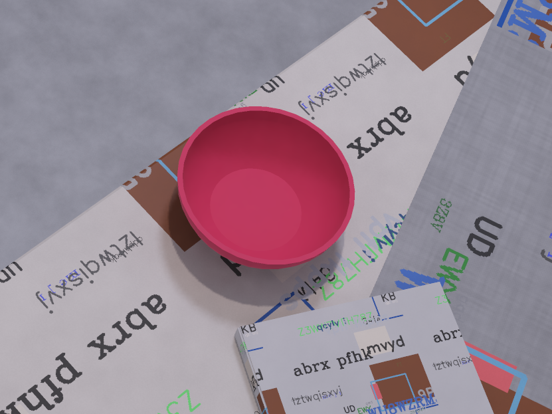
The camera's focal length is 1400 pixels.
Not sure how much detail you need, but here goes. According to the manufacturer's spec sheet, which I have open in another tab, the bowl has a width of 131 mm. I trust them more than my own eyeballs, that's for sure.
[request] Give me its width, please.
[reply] 131 mm
